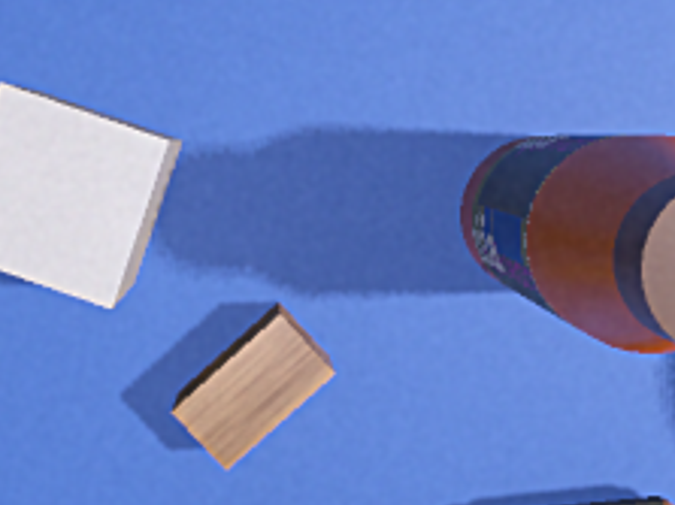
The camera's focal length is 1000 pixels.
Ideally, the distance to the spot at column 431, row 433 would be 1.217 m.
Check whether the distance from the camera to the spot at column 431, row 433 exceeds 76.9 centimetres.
nope
